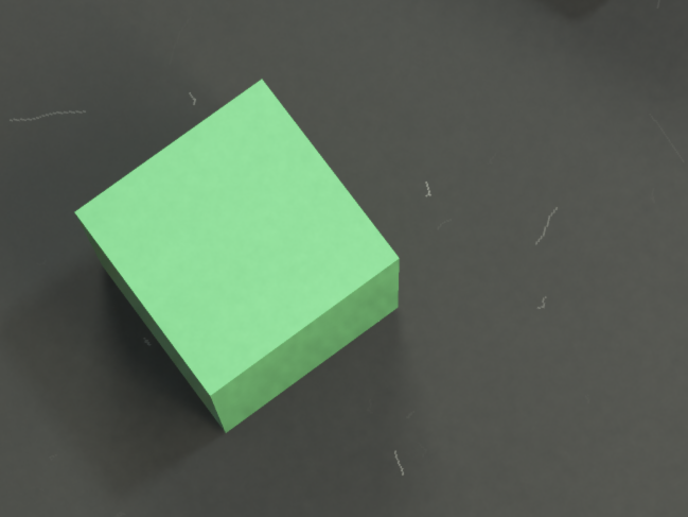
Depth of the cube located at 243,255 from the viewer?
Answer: 0.369 m, roughly.
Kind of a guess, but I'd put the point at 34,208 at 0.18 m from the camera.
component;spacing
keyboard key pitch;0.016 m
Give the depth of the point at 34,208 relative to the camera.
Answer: Close to 0.409 m.
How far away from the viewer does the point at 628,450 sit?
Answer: The depth is 0.398 m.
